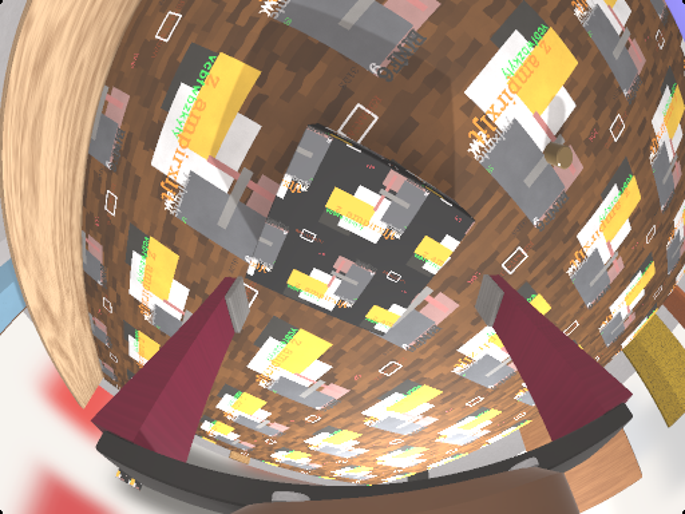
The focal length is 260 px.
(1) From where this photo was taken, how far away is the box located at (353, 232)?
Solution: 21.5cm
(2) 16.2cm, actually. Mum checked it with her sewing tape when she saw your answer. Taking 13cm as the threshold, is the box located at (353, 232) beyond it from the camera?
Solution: yep
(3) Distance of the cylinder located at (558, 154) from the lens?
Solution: 14.5cm
